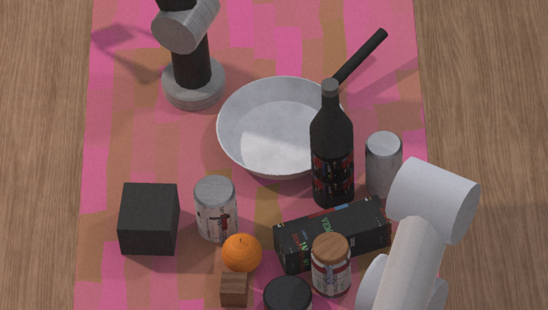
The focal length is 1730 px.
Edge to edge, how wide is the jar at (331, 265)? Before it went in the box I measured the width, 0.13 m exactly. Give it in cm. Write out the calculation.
Physical size: about 13.0 cm (as stated)
No estimate is needed, so the answer is 13.0 cm.
